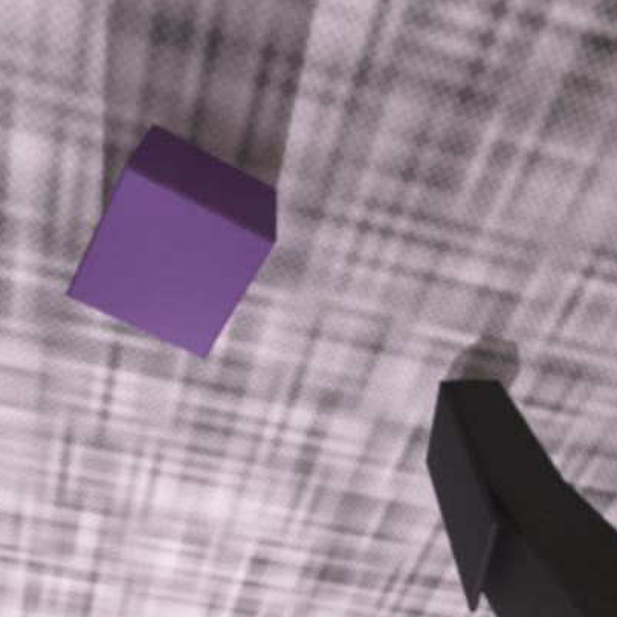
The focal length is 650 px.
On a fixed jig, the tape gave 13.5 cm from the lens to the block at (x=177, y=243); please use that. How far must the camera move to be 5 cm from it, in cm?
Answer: 8.5 cm
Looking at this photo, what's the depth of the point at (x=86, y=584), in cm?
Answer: approximately 23.5 cm
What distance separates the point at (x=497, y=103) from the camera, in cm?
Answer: approximately 15.8 cm
